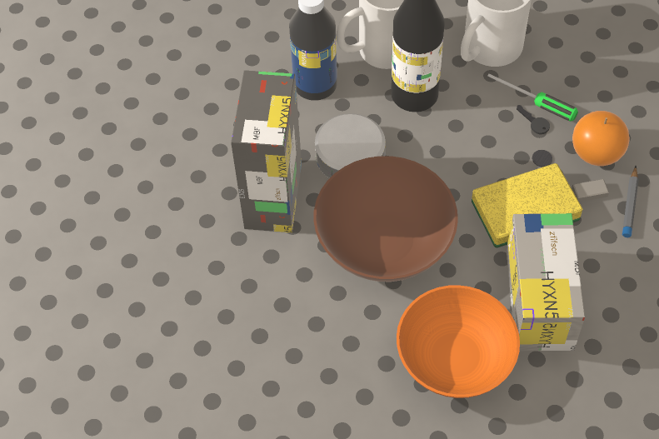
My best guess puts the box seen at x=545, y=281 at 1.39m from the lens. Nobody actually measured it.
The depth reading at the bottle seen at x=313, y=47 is 1.47m.
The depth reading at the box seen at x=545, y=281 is 1.32m.
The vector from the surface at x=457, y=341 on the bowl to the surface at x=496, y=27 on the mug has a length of 0.4m.
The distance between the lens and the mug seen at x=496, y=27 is 1.52m.
